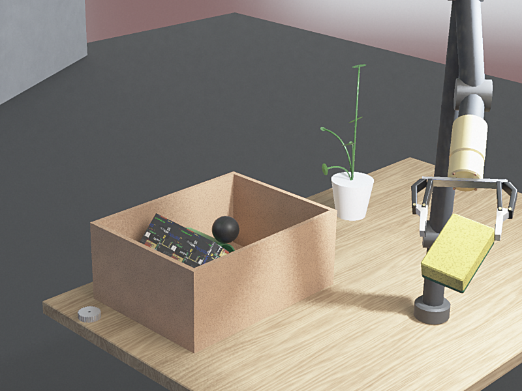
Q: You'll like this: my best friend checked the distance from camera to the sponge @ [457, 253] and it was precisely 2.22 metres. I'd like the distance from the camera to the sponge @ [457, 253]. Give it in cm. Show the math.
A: Distance from the camera = 222.0 cm, as given
Answer: 222.0 cm
